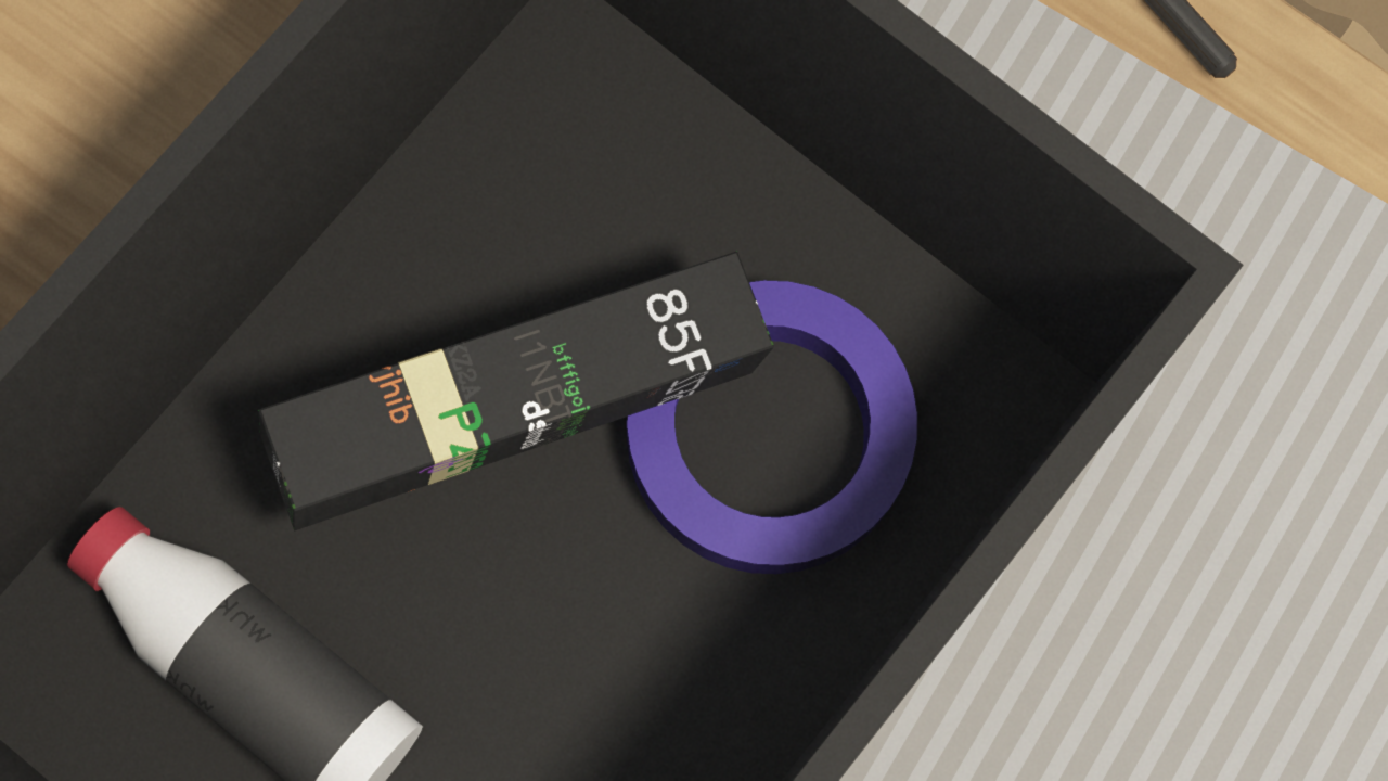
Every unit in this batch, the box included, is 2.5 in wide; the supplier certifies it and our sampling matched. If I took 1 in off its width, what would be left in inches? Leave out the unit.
1.5
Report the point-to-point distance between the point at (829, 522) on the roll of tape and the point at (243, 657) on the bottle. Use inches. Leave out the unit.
11.9
